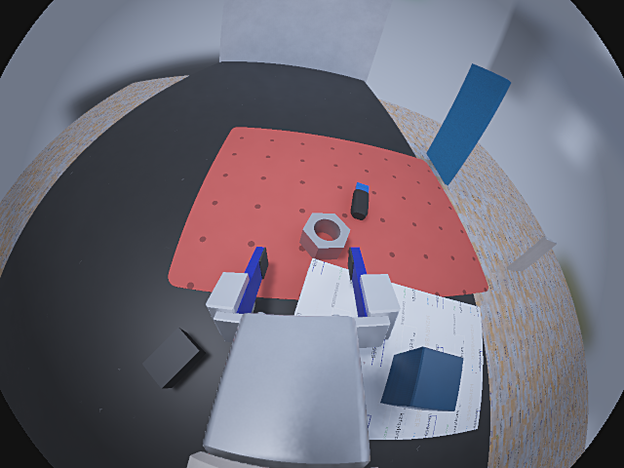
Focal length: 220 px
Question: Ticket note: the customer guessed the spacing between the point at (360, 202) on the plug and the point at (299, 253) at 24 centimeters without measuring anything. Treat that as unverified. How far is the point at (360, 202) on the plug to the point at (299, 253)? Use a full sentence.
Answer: The direct distance between the point at (360, 202) on the plug and the point at (299, 253) works out to 9 centimeters.

